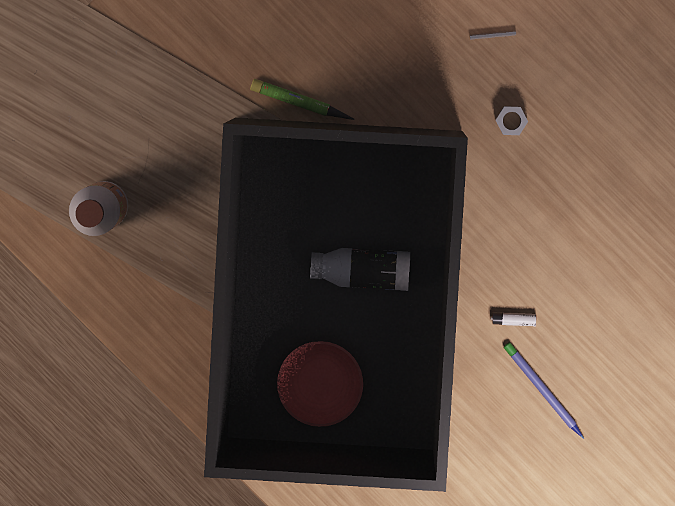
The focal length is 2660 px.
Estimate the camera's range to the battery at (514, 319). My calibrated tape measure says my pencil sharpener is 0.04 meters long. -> I'd say 3.05 meters.
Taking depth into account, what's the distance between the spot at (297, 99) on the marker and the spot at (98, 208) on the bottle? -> Looks like 0.28 meters.
